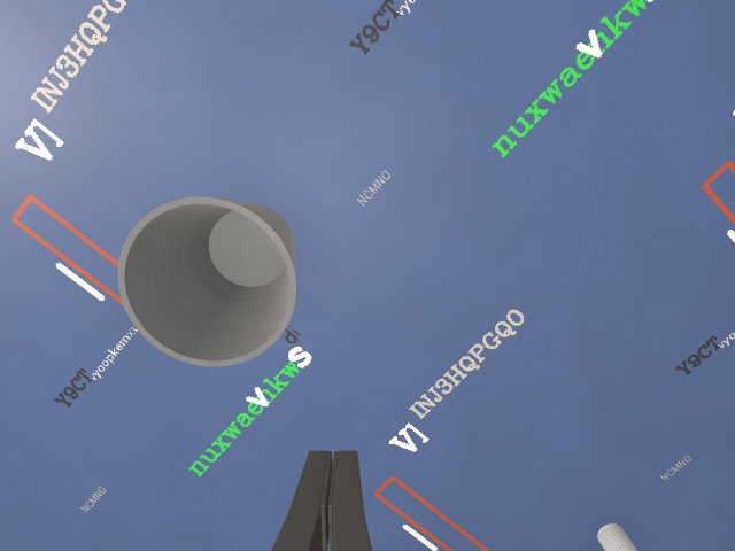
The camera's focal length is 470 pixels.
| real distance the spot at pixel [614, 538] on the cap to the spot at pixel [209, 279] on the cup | 338mm |
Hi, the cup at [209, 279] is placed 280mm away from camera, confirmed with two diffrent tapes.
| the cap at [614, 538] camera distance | 343mm |
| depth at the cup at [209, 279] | 280mm |
